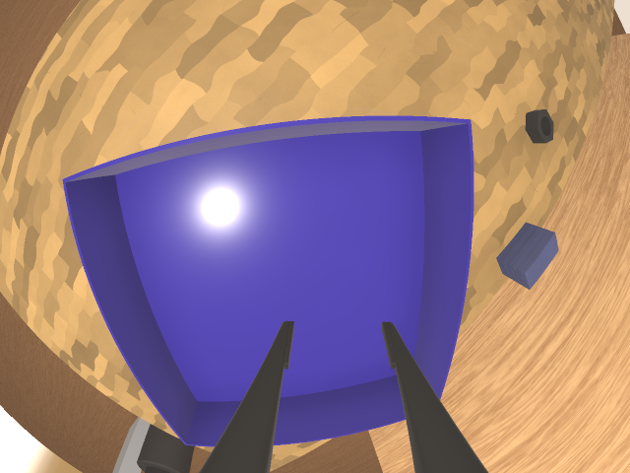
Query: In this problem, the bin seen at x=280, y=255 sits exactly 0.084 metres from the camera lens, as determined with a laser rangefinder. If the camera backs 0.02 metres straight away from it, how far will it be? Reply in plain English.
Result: That comes to 0.104 metres.
